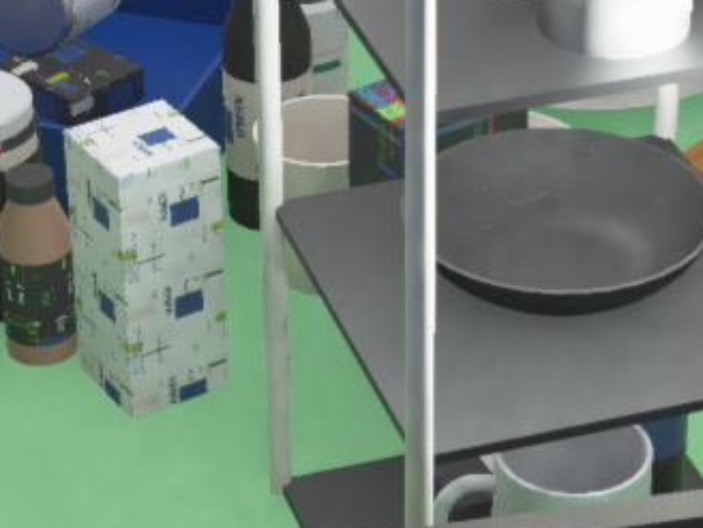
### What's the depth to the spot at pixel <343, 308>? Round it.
1.5 meters.

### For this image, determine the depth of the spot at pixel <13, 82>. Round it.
1.9 meters.

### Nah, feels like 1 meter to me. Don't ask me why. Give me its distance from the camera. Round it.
1.9 meters.

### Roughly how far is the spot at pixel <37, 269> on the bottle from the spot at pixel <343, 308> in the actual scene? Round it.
0.3 meters.

